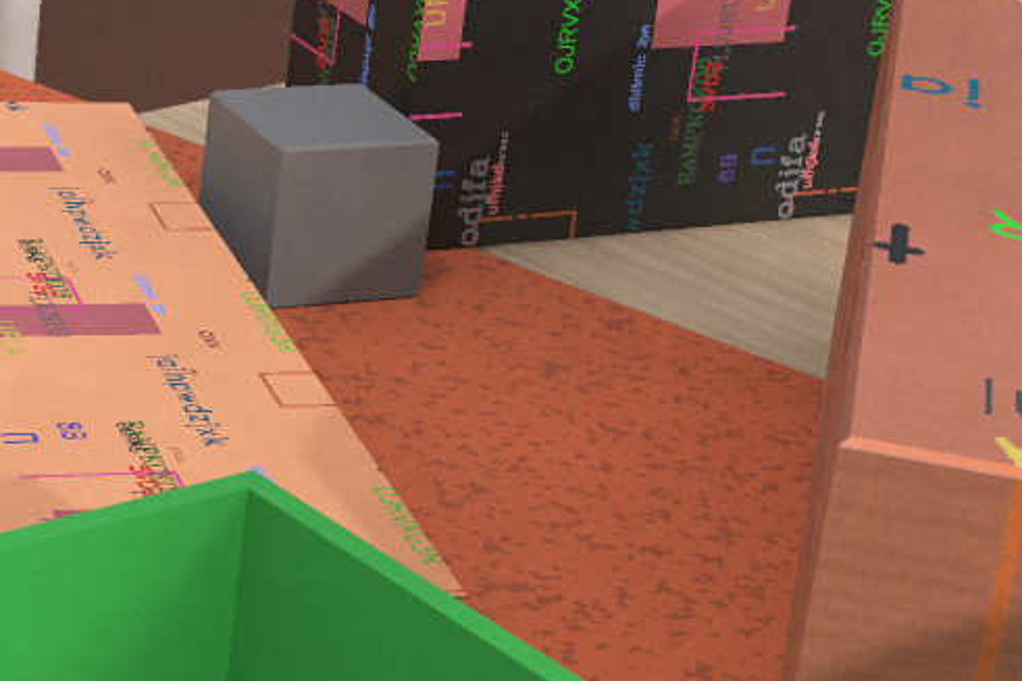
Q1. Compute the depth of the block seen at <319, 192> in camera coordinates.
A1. Around 43.8 centimeters.

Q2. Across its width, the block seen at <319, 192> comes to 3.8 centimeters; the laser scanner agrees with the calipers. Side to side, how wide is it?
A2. 3.8 centimeters.

